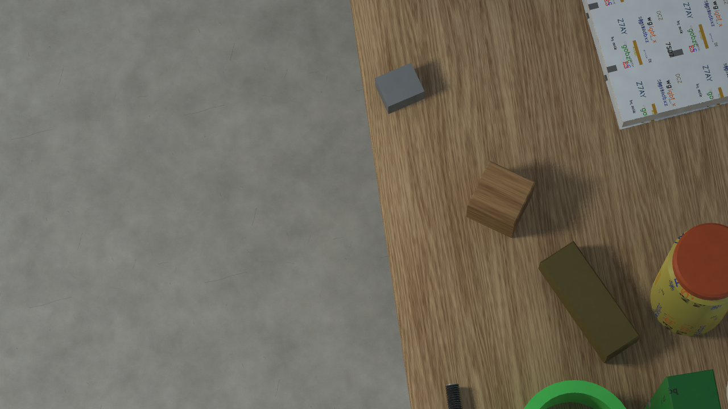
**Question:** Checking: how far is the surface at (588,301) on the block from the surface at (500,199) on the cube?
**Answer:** It comes to 0.11 m.

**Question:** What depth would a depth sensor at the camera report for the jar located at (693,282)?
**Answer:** It's 1.67 m away.

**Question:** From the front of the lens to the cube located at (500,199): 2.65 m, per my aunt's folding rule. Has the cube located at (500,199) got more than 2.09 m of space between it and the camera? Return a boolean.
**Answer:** True

